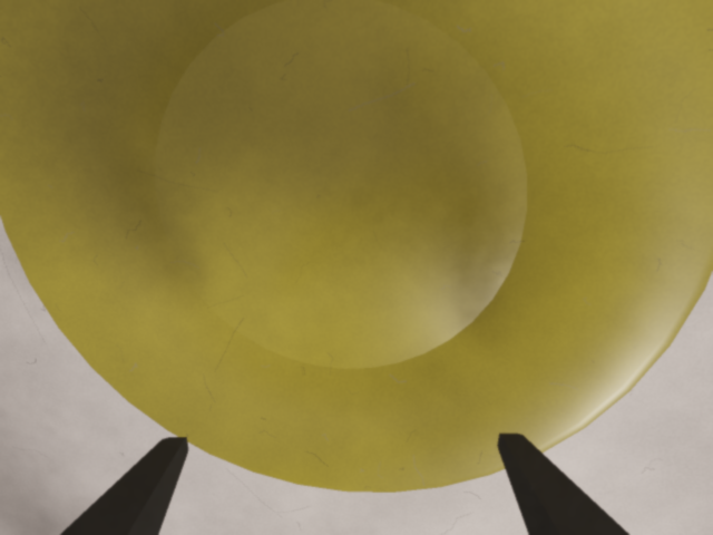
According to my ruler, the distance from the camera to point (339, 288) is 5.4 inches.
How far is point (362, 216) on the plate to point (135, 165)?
2.8 inches
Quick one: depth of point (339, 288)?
5.4 inches
